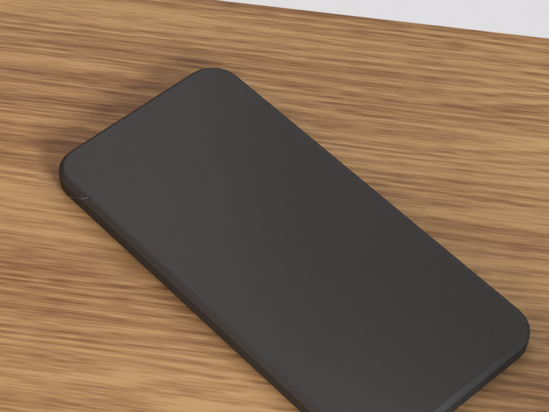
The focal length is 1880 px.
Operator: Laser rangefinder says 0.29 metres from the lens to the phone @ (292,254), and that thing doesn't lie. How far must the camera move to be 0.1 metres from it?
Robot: 0.19 metres.
